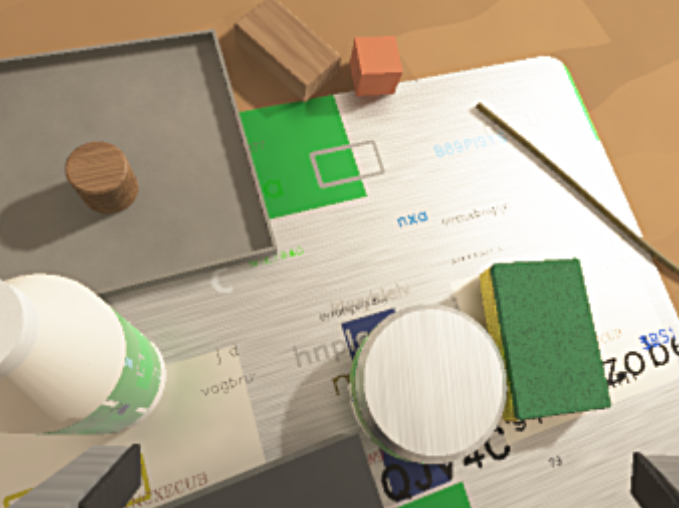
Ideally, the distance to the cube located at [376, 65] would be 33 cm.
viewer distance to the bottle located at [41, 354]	19.8 cm
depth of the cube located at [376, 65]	38.3 cm
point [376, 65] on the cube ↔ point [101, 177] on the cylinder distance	17.7 cm
